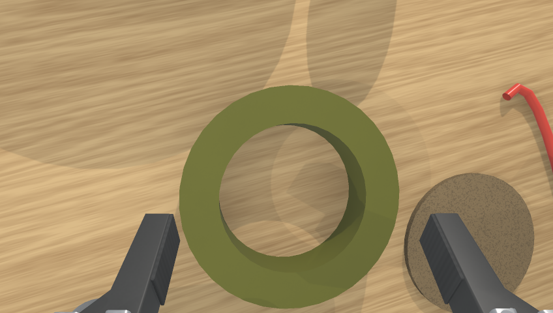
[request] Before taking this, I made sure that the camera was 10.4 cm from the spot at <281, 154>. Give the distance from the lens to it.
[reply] 10.4 cm
